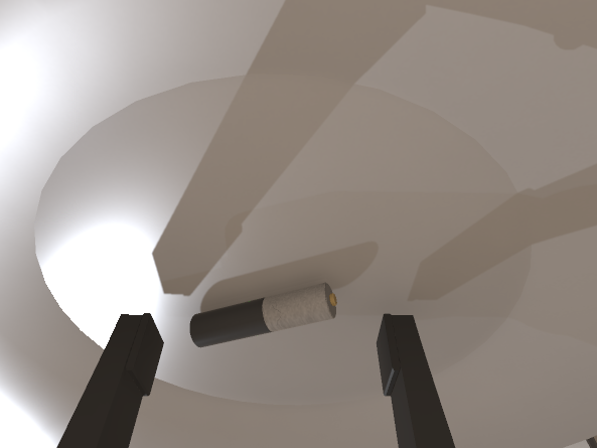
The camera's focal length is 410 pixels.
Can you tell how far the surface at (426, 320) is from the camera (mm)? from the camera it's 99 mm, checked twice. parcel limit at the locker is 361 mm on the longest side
99
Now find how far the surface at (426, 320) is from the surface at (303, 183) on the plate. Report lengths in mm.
51
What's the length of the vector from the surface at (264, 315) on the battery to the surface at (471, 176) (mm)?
50
